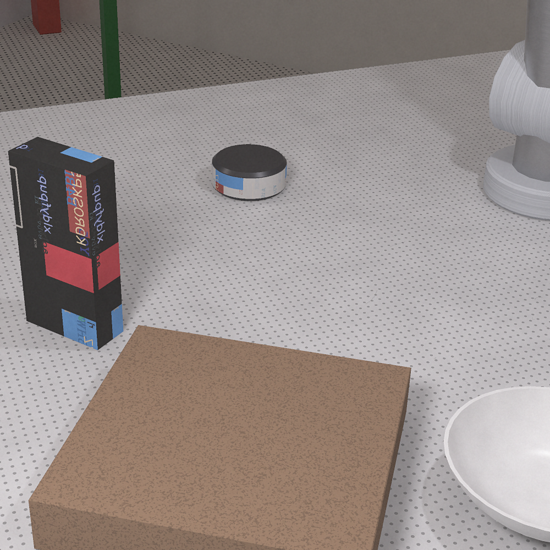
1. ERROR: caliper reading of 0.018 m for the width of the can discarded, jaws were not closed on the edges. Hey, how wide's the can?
0.083 m
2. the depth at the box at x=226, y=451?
0.761 m
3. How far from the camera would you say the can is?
1.181 m
